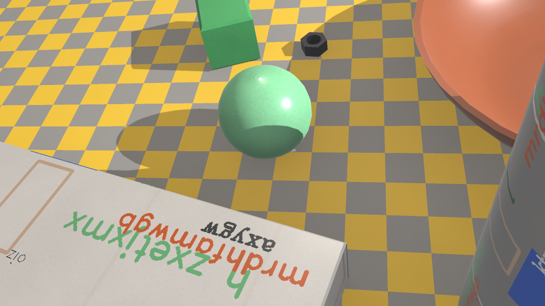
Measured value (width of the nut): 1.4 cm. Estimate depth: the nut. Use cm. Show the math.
Physical span ≈ 1.4 cm, as given
Opposite edges: (301, 45), (327, 43)
Span in the image = √((327 - 301)² + (45 - 43)²) = 26 px
Focal length ≈ 490 px
Depth = focal length · physical span / span in the image = 490 · 1.4 / 26 = 26.4 cm
